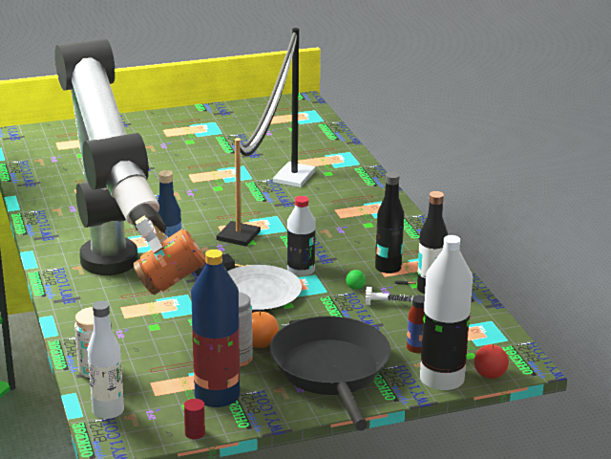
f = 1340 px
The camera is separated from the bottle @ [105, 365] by 2.5 metres.
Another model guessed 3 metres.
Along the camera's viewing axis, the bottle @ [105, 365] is 2.5 metres out.
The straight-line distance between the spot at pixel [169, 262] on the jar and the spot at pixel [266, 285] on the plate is 0.5 metres.
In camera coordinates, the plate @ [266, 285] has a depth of 2.9 metres.
